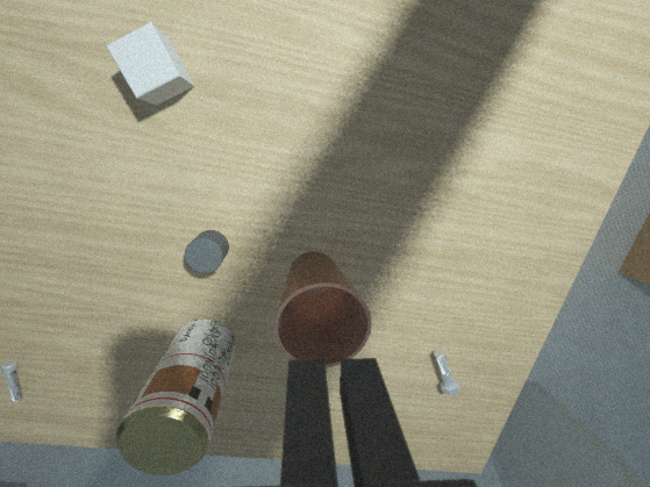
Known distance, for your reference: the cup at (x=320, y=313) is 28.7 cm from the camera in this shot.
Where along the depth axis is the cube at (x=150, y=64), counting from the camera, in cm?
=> 20.7 cm
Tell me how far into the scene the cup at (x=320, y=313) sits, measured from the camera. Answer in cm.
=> 28.7 cm
